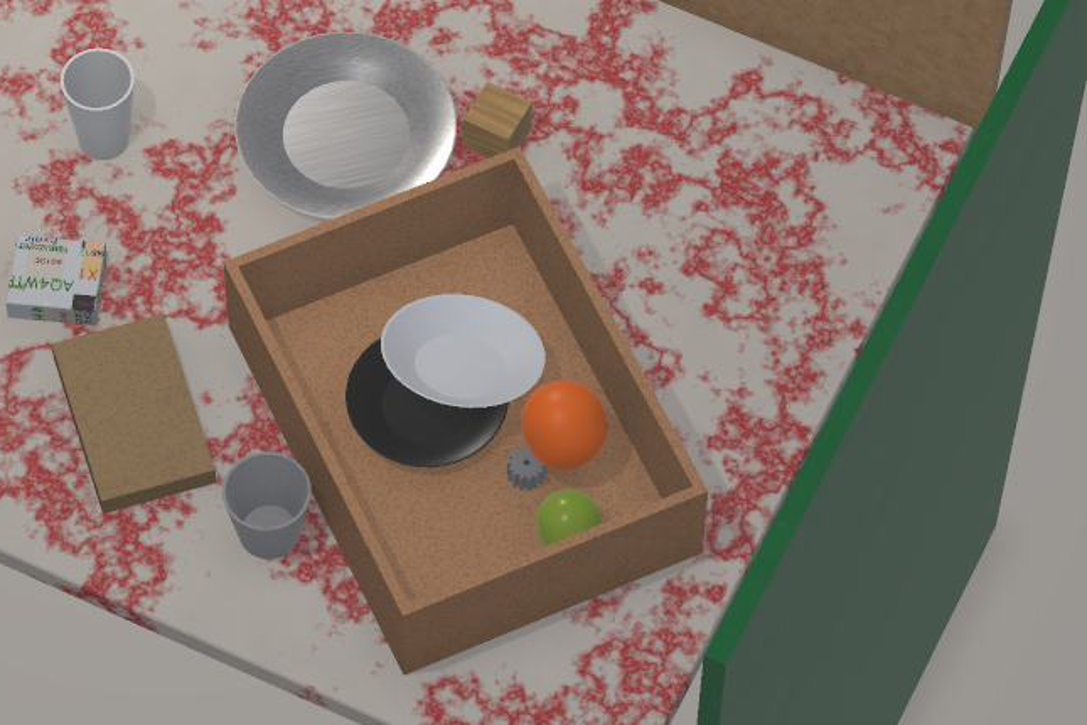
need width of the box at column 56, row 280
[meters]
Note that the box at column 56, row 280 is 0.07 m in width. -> 0.07 m.
